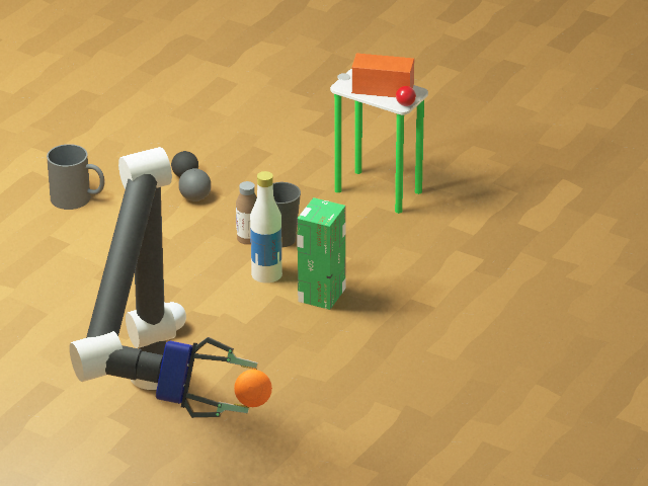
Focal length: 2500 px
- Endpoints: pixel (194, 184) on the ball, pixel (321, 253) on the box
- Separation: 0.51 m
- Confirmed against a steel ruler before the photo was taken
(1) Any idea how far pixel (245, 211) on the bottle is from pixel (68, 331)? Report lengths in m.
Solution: 0.52 m
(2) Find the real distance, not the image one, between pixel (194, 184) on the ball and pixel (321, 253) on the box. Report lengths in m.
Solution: 0.51 m
